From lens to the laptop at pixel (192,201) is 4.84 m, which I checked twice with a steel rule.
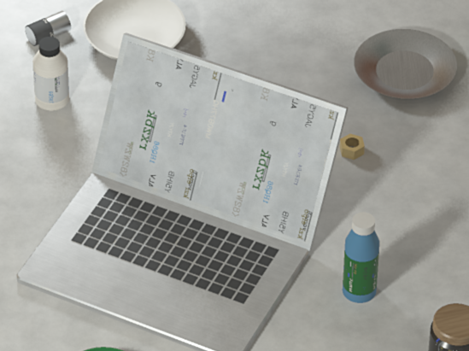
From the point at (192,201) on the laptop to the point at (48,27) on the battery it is 0.53 m.
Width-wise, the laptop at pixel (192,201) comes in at 0.43 m.
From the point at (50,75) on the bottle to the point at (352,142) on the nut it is 0.57 m.
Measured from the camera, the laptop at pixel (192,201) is 4.84 m away.
